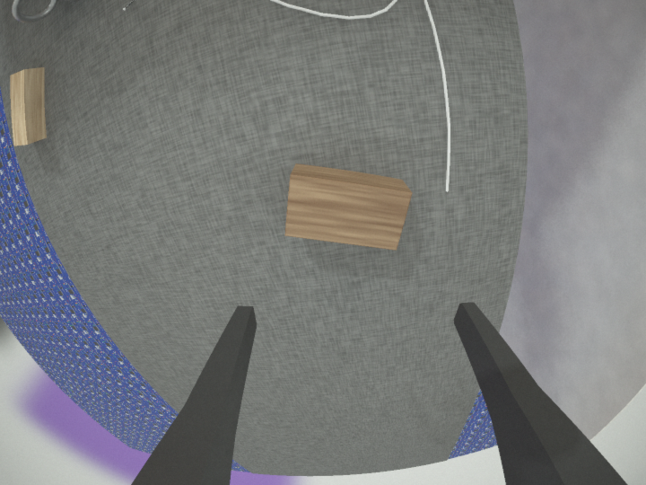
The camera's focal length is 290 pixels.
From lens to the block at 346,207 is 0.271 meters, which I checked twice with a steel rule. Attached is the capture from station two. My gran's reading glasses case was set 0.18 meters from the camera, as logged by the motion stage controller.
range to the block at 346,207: 0.271 meters
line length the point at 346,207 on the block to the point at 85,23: 0.411 meters
